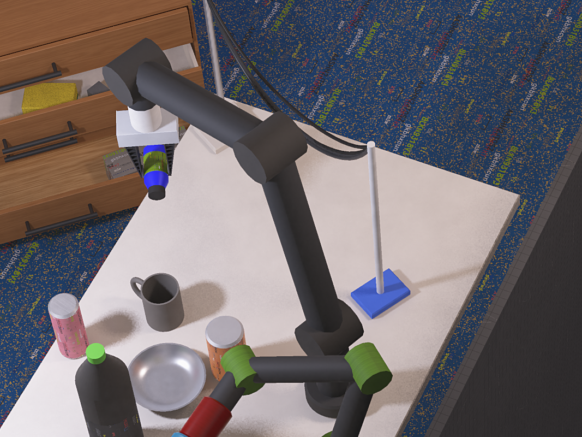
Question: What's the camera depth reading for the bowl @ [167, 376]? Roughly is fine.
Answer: about 3.9 m

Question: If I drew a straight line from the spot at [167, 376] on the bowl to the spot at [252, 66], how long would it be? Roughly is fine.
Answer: about 0.6 m

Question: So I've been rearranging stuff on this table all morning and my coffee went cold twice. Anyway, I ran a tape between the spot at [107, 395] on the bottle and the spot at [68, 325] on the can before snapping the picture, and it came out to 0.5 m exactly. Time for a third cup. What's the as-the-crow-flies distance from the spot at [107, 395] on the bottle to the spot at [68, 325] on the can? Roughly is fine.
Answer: 0.5 m

